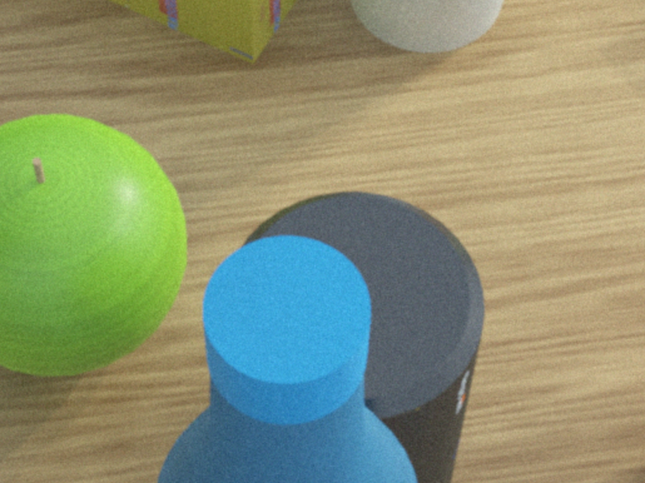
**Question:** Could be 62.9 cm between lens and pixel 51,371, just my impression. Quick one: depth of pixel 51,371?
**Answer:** It's 52.5 cm away.

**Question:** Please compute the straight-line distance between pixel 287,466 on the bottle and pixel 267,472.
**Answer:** Just about 0.5 cm.

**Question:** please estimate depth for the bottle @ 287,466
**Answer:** 33.2 cm.

